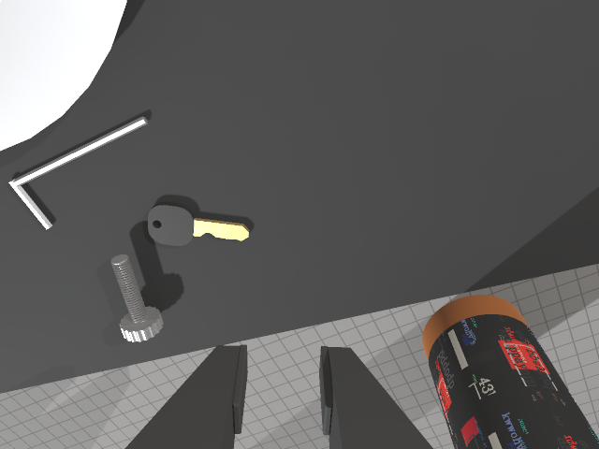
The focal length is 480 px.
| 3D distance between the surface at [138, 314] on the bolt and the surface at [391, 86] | 152 millimeters |
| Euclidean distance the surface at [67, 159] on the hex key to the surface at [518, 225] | 197 millimeters |
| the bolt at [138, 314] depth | 228 millimeters |
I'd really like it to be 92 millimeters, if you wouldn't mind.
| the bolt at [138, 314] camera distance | 228 millimeters |
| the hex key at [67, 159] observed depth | 201 millimeters |
